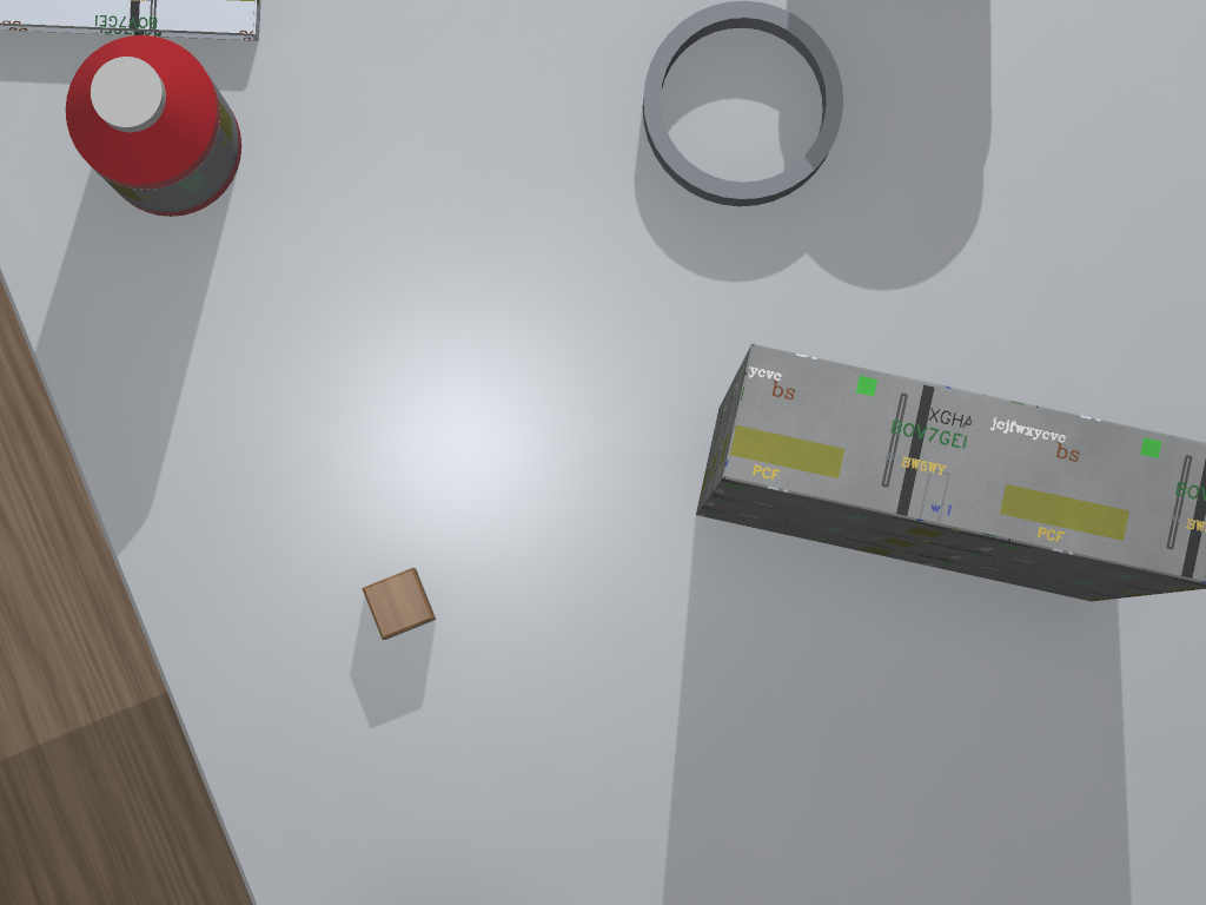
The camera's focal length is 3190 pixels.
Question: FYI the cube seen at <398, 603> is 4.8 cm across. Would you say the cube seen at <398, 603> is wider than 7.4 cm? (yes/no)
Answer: No

